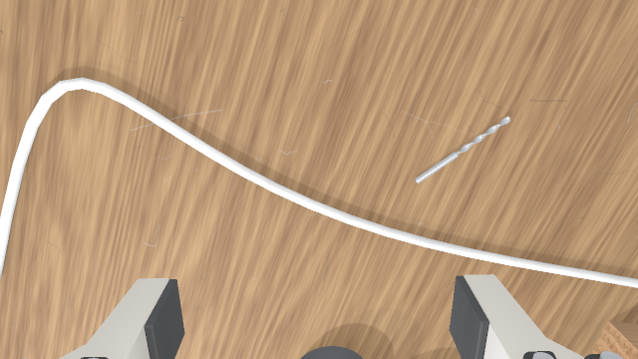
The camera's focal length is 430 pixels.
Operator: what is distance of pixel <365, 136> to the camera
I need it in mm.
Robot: It's about 216 mm away.
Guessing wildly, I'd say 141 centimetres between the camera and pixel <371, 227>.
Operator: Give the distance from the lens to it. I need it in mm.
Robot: About 229 mm.
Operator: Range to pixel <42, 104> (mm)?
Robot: I'd say 199 mm.
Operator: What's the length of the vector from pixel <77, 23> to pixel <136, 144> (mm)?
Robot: Looks like 59 mm.
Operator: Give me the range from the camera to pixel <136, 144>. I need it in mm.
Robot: About 212 mm.
